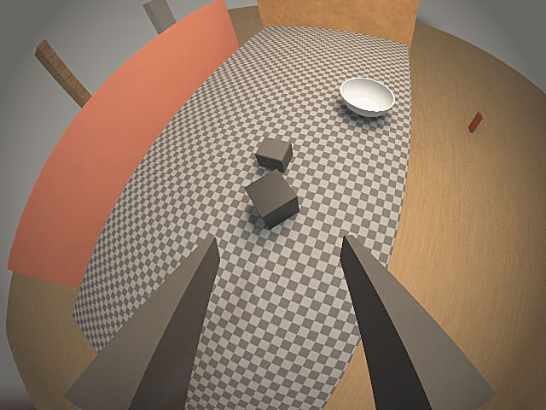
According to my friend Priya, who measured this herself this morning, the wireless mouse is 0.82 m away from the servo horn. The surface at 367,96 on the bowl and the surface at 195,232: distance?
0.446 m
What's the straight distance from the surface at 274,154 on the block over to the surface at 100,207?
0.581 m
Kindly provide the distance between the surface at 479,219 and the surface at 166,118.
1.848 m
